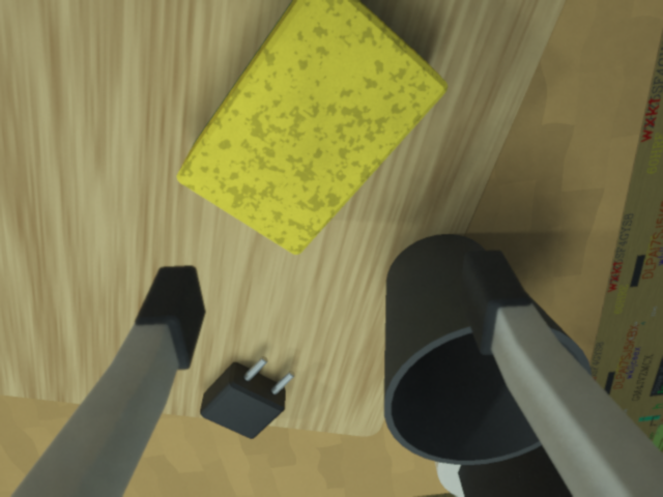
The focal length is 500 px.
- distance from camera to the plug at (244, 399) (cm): 28.4
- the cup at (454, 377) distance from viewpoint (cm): 25.4
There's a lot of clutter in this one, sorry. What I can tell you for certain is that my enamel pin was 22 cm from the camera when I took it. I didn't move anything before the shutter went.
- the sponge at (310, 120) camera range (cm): 18.5
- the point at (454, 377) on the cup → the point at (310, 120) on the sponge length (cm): 14.9
